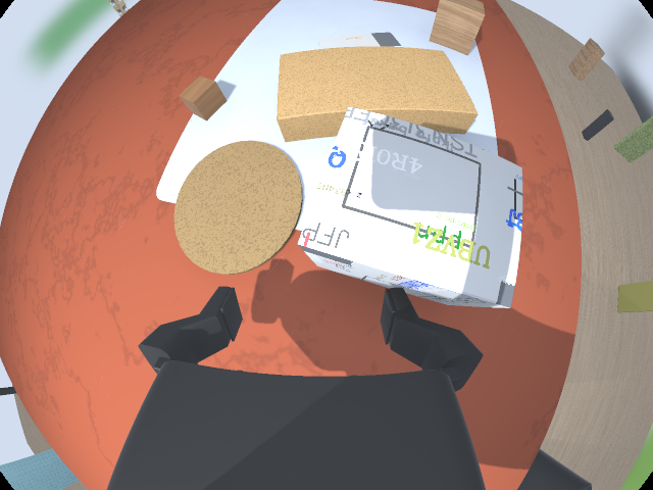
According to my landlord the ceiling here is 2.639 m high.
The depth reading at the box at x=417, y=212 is 0.087 m.
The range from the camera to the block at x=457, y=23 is 0.159 m.
